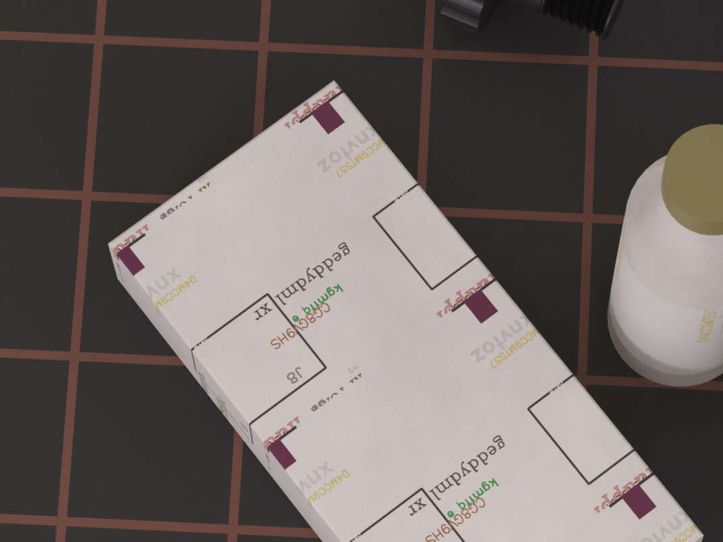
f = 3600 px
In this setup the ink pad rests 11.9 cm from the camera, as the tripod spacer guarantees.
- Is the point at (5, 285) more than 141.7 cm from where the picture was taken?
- no
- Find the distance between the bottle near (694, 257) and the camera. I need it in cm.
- 106.8 cm
